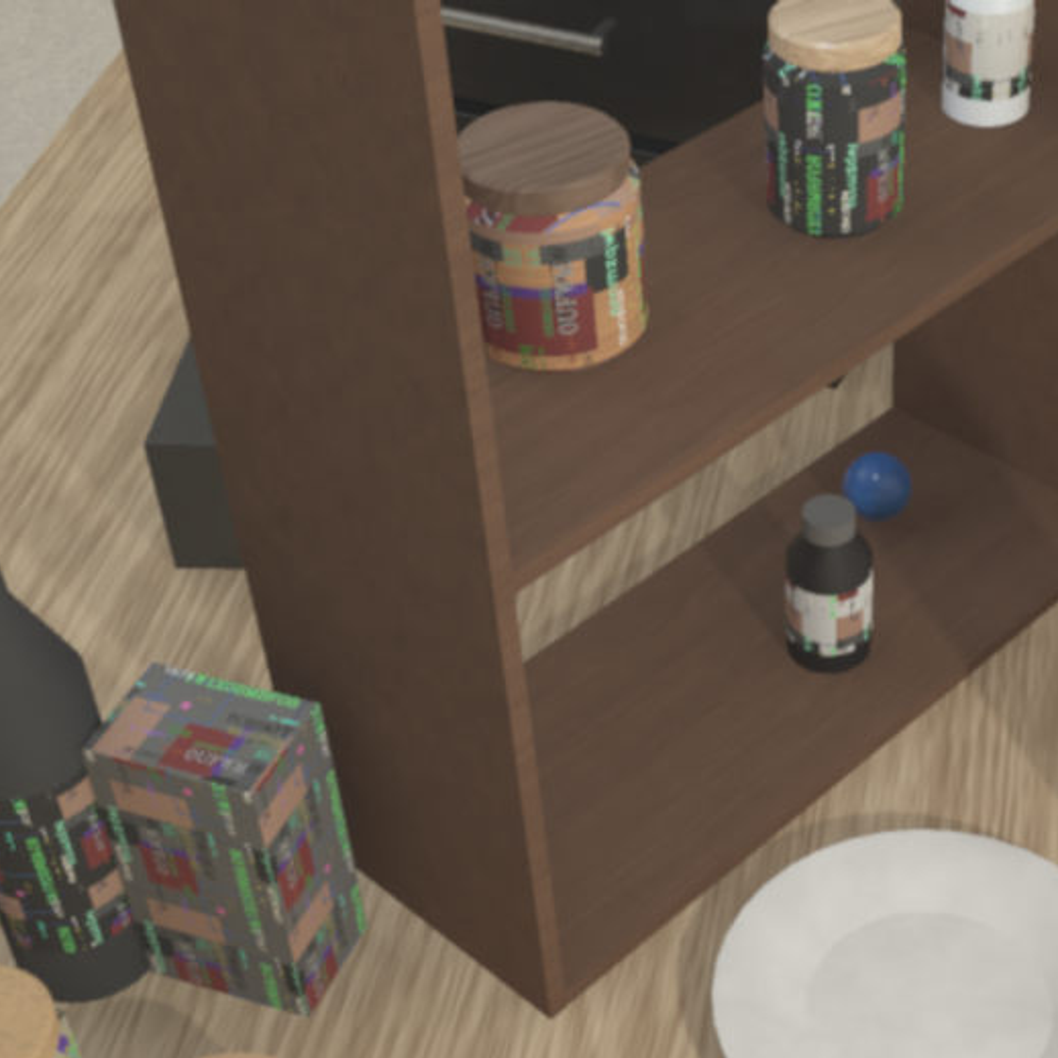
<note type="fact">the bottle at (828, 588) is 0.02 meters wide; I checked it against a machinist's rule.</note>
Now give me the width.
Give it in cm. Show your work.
Actual span ≈ 2.0 cm (given)
No estimate is needed, so the answer is 2.0 cm.
